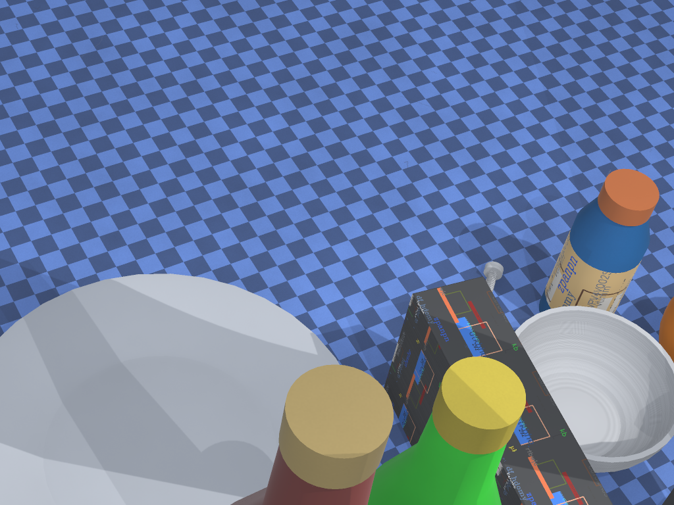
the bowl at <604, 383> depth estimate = 0.731 meters
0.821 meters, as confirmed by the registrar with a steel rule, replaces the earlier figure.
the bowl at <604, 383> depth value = 0.821 meters
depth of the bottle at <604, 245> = 0.779 meters
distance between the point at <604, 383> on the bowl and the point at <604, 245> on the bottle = 0.098 meters
